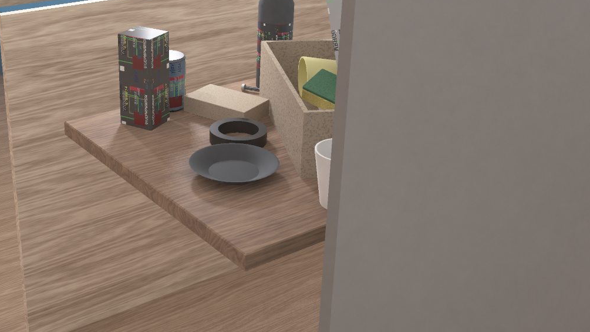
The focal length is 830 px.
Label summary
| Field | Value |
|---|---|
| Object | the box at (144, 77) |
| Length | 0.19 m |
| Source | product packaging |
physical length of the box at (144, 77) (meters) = 0.19
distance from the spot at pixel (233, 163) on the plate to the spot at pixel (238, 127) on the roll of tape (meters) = 0.14
